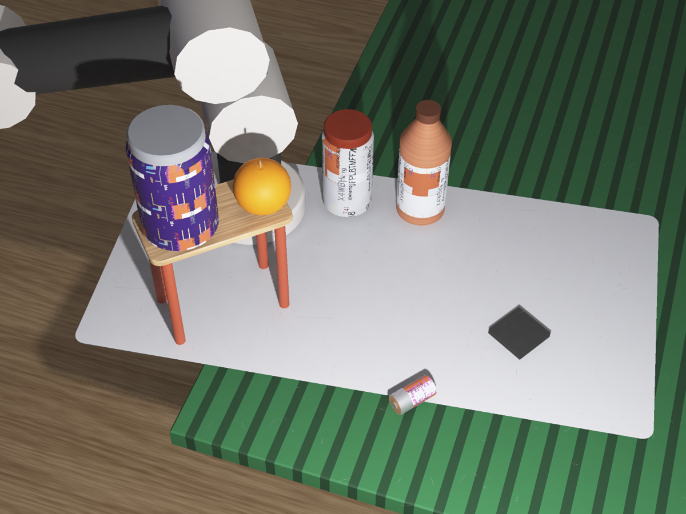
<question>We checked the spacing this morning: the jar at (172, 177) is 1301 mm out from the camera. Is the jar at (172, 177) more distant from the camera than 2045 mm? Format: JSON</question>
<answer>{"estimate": false}</answer>
